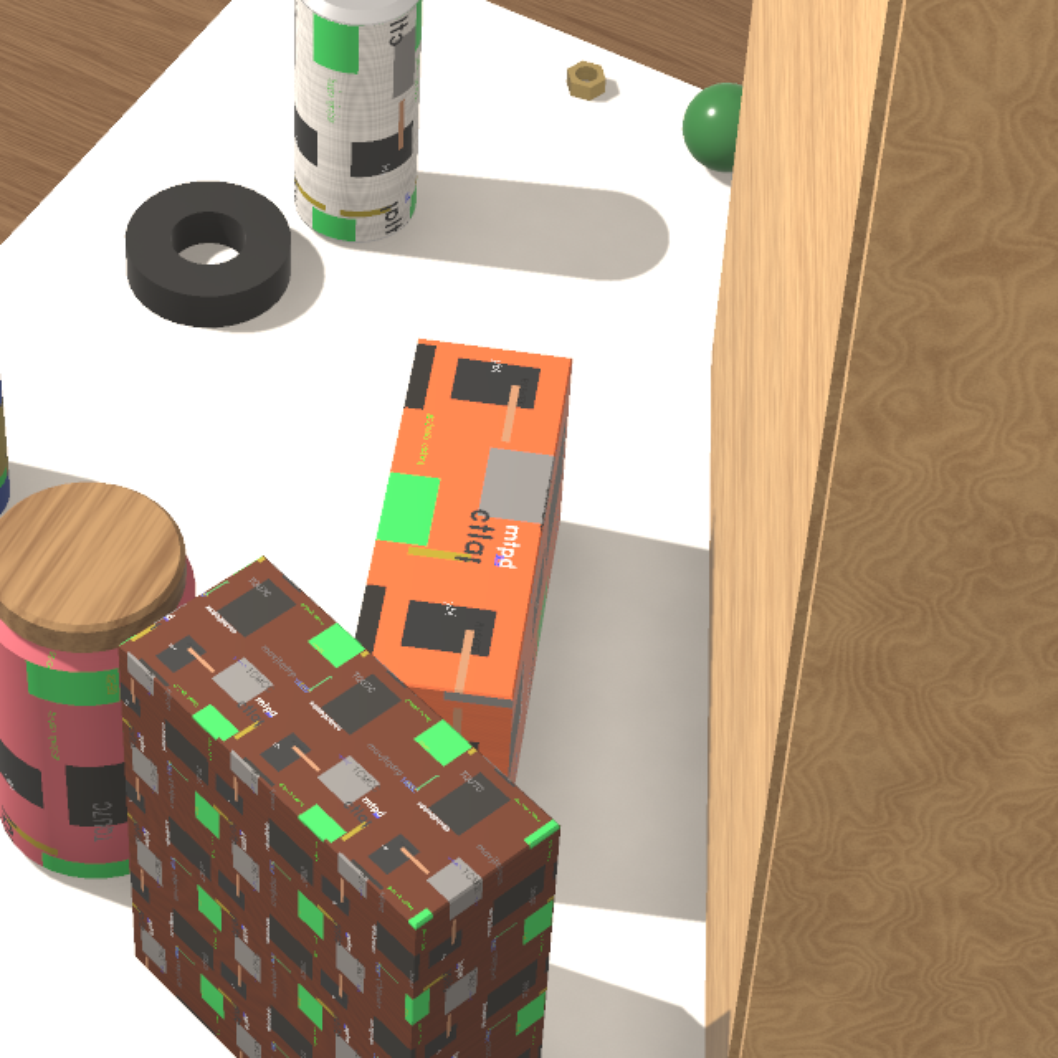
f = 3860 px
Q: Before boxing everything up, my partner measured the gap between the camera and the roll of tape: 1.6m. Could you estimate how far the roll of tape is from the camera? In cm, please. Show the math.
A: Depth ≈ 160.0 cm (as stated)
So the depth is 160.0 cm.
